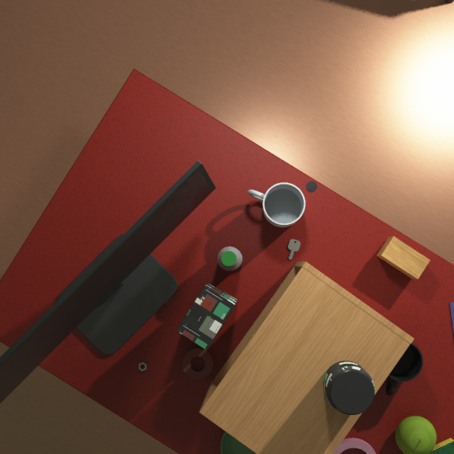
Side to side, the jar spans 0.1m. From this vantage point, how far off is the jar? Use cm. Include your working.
Real size ≈ 10.0 cm (as stated)
Edges: (328, 368), (367, 407)
Size in the image = sqrt((367 - 328)^2 + (407 - 368)^2) = 55 px
Focal length ≈ 780 px
Depth = focal length * real size / size in the image = 780 * 10.0 / 55 = 141.8 cm
